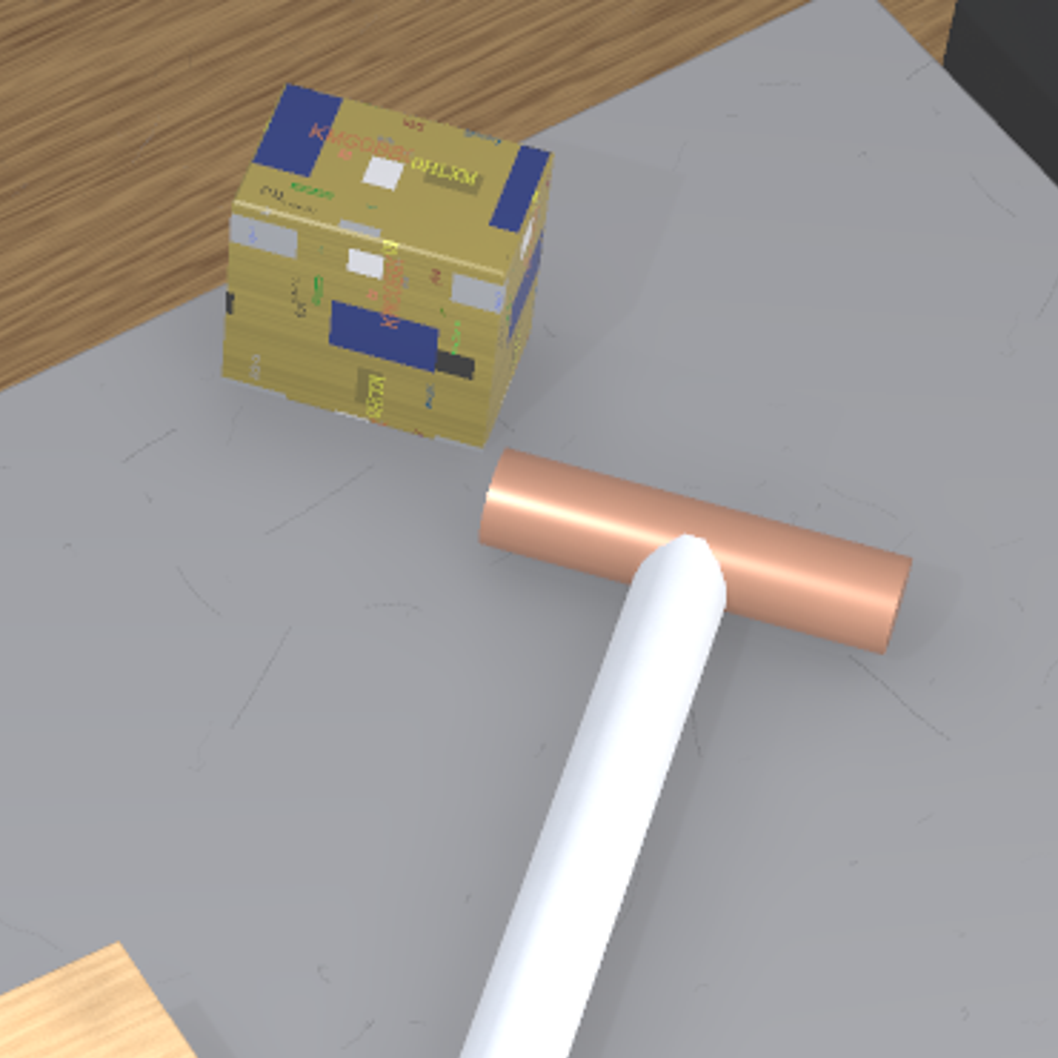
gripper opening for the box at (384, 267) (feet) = 0.3
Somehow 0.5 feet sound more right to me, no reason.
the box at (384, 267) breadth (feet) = 0.3
